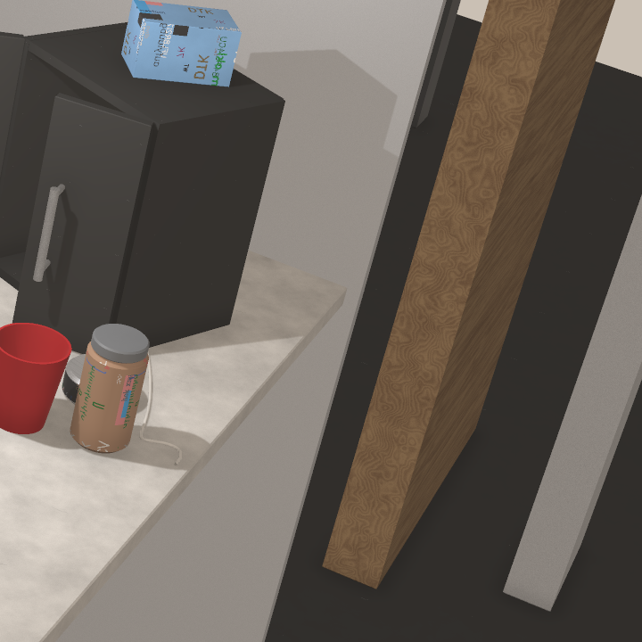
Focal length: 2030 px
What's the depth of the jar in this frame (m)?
2.26 meters.
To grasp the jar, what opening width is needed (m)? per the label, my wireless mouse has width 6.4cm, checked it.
0.07 meters.
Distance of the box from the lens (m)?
2.44 meters.
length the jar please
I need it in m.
0.15 meters.
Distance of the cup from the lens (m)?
2.26 meters.
